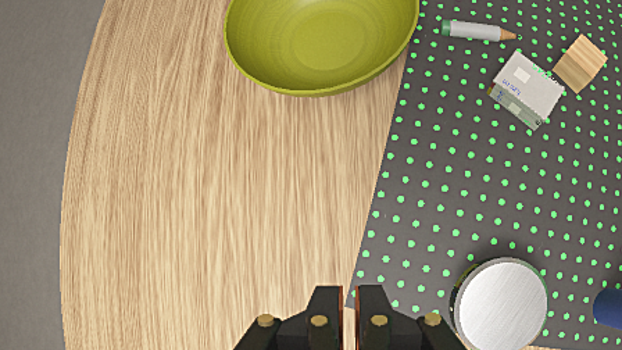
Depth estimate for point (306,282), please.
Roughly 0.312 m.
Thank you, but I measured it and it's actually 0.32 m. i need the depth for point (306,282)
0.32 m.
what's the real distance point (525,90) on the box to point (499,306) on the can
Roughly 0.197 m.
